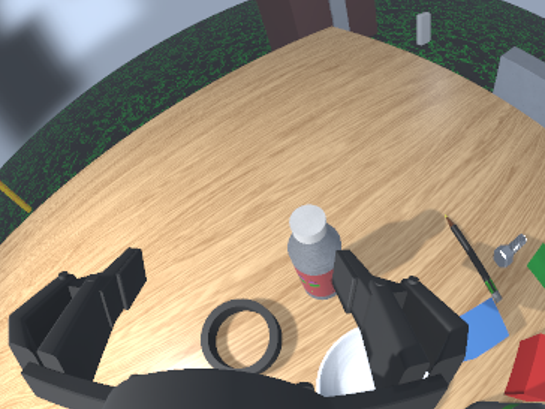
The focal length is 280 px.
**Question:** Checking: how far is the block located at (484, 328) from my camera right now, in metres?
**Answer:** 0.21 m.

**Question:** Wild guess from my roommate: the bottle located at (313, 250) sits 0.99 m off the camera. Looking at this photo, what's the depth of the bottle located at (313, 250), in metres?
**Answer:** 0.23 m.

